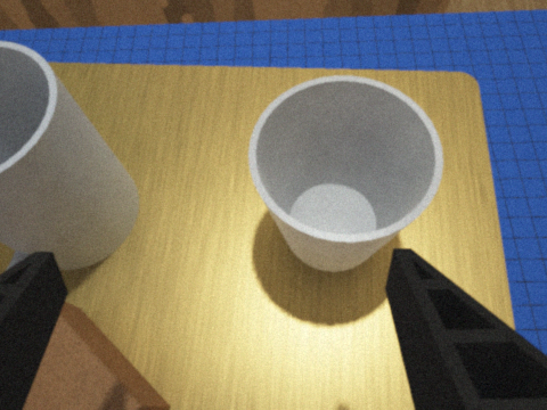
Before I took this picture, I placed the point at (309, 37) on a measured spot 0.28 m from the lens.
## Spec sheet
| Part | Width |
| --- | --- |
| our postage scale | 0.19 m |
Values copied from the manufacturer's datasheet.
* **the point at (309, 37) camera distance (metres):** 0.28
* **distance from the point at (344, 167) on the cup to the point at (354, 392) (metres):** 0.104
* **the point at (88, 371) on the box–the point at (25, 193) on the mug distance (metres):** 0.069
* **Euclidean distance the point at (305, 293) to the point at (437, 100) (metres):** 0.136
